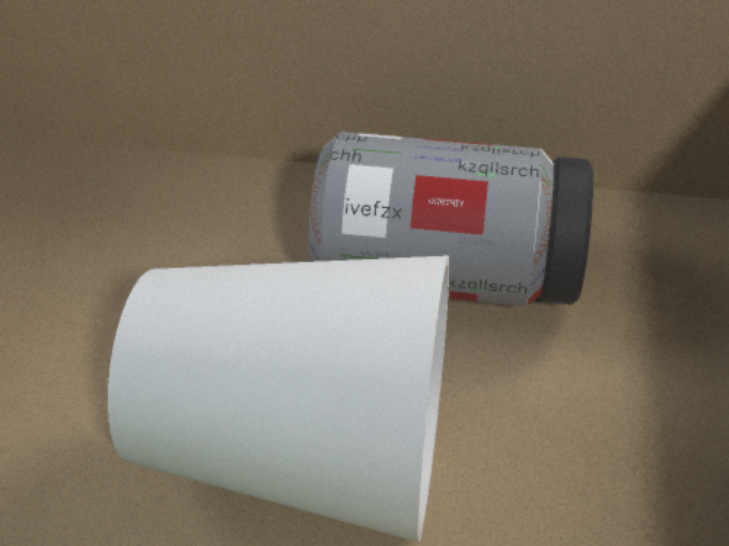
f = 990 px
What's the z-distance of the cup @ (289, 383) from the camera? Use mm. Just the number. 285
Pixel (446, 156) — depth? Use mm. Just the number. 377
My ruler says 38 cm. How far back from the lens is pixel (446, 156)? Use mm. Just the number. 380
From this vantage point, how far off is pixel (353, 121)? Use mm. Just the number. 458
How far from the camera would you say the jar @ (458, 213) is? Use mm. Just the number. 369
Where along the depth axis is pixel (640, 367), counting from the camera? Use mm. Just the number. 387
